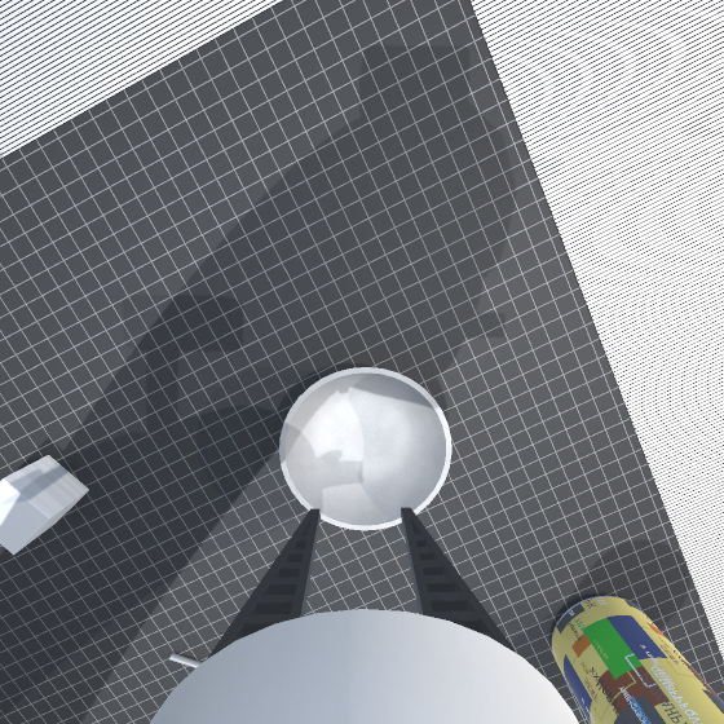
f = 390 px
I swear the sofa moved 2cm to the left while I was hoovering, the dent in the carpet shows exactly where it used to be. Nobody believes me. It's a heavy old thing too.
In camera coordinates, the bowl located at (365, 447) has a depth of 23.5cm.
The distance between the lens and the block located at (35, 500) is 21.1cm.
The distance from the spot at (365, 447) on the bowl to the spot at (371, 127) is 17.9cm.
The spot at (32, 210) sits 21.4cm from the camera.
